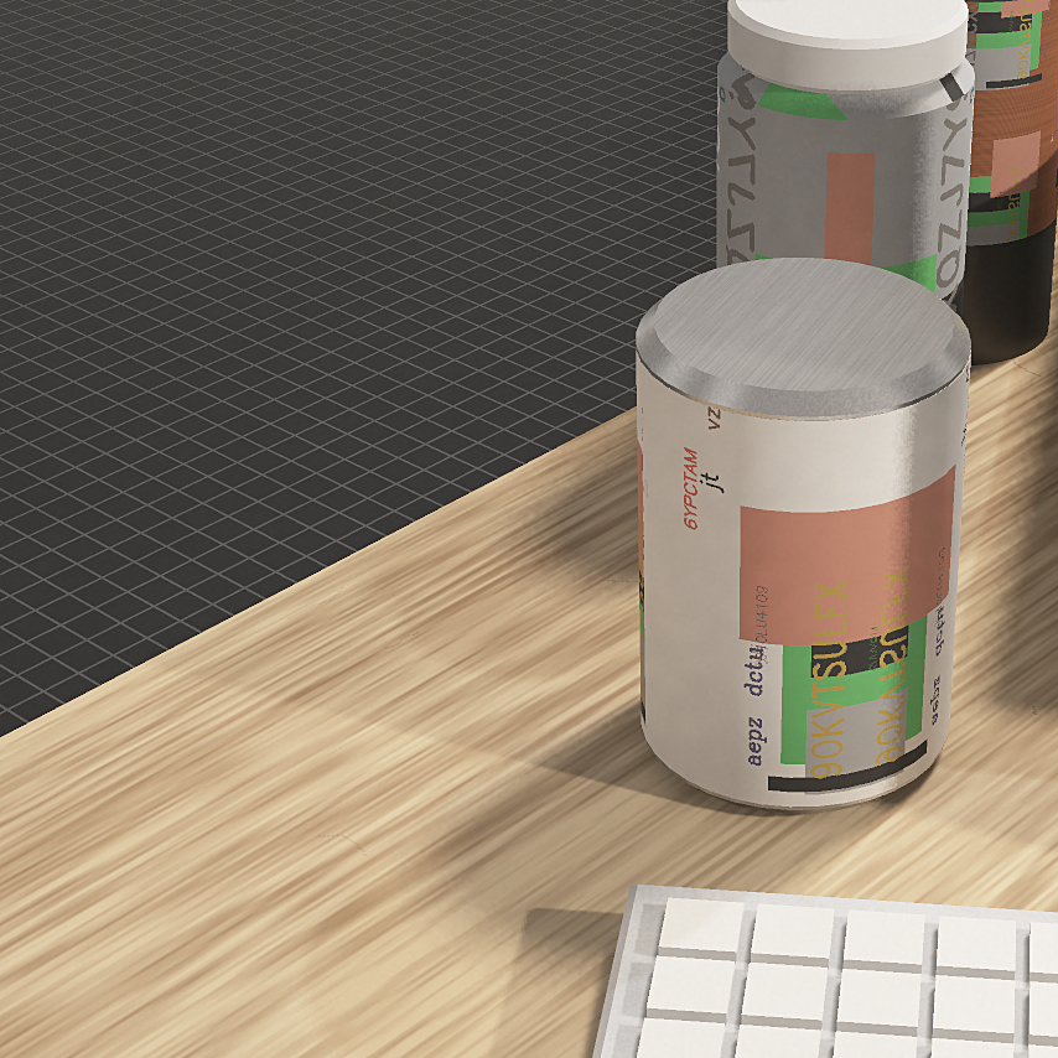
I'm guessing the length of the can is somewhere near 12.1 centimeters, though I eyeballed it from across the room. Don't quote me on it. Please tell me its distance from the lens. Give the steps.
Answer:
True size ≈ 12.7 cm
Edges: (803, 258), (803, 813)
Size in pixels = 813 − 258 = 555 px
Focal length ≈ 2670 px
Depth = focal length × true size / size in pixels = 2670 × 12.7 / 555 = 61.1 cm
